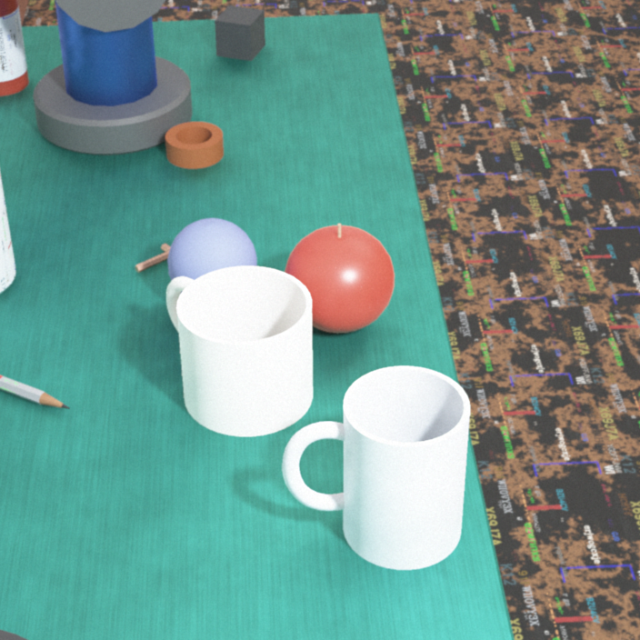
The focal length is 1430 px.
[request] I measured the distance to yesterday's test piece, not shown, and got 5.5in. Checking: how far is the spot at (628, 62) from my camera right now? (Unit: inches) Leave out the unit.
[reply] 130.9
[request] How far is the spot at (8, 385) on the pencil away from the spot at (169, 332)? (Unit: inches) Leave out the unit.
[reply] 5.1
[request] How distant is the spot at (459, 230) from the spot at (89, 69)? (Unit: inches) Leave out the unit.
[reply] 62
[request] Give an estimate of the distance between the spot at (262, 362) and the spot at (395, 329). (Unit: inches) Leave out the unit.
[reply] 6.4
